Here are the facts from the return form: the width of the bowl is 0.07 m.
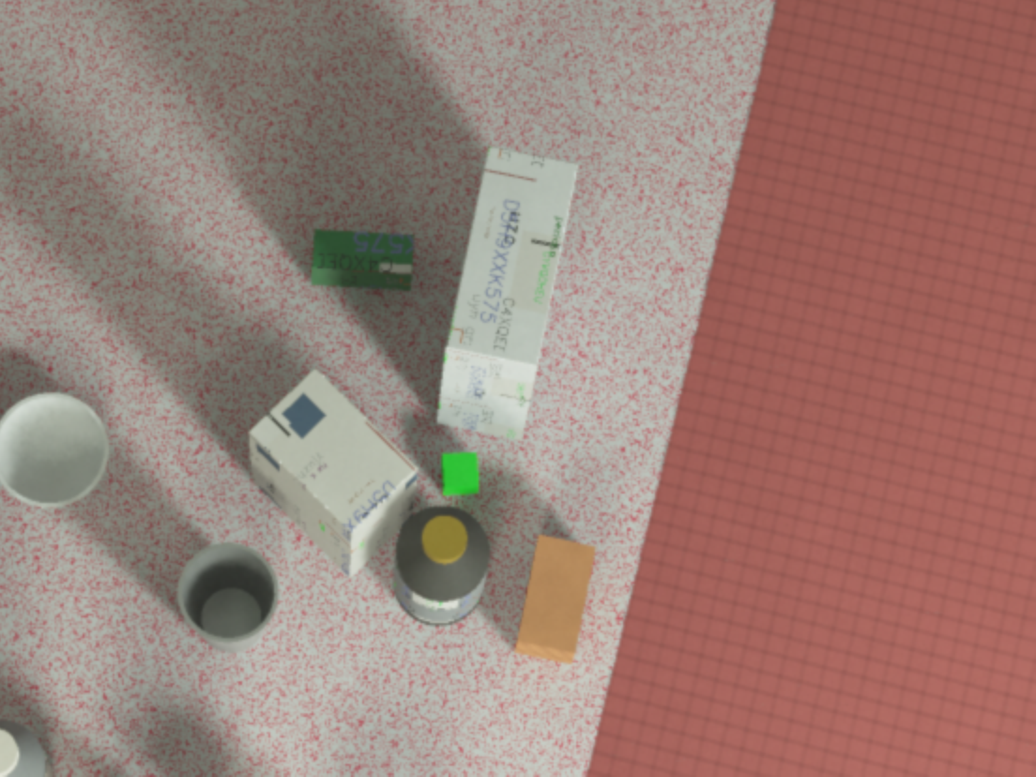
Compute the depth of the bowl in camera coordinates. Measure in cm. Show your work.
True span ≈ 7.0 cm (given)
Endpoints: (8, 491), (89, 410)
Span in pixels = √((89 − 8)² + (491 − 410)²) = 115 px
Focal length ≈ 3840 px
Distance = focal length × true span / span in pixels = 3840 × 7.0 / 115 = 233.7 cm
